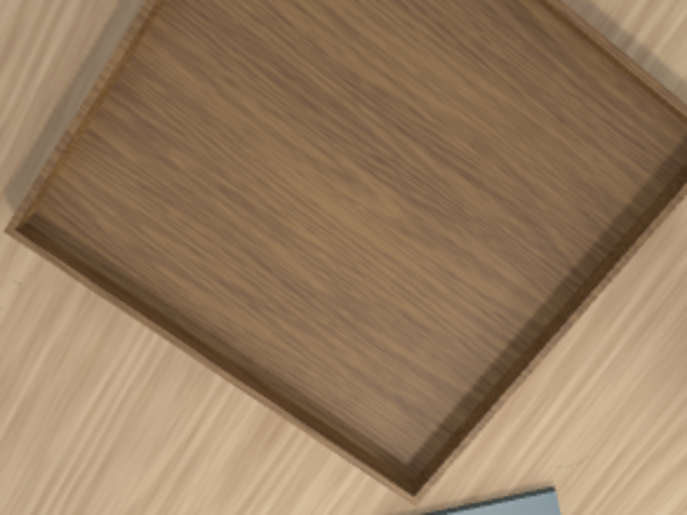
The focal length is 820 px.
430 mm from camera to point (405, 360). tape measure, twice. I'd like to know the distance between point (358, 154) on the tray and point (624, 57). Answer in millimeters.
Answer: Straight line: 129 mm.
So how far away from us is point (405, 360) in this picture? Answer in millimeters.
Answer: According to the information above, 430 mm.
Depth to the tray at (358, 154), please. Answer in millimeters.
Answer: Depth: 405 mm.
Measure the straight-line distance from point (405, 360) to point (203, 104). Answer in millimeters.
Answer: It comes to 165 mm.
